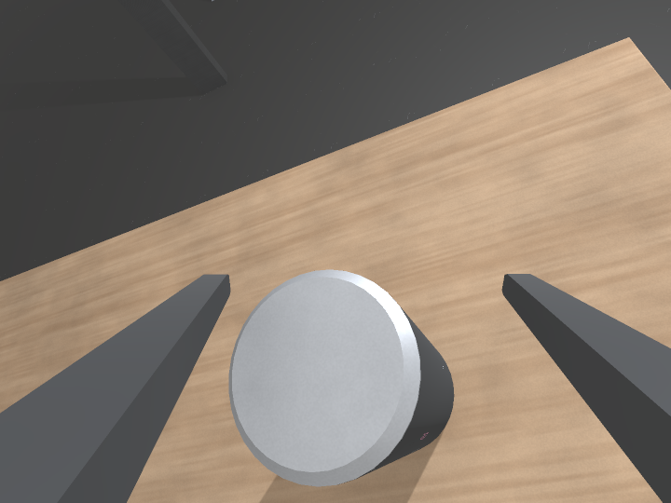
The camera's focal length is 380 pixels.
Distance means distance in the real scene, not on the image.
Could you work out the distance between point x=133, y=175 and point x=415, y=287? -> 206.4cm
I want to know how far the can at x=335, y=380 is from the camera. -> 11.4cm
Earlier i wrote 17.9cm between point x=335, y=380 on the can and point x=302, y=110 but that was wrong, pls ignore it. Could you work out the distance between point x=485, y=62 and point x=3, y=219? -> 269.6cm
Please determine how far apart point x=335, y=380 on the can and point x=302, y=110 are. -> 171.5cm
